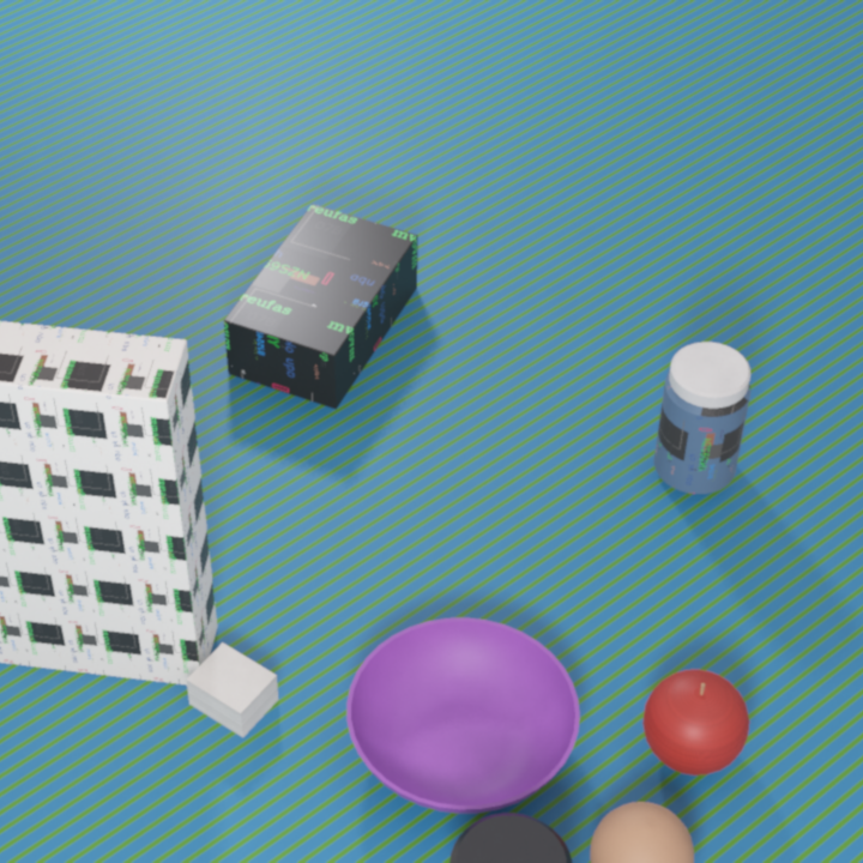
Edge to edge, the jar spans 0.06 m.
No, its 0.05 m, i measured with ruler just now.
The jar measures 0.05 m across.
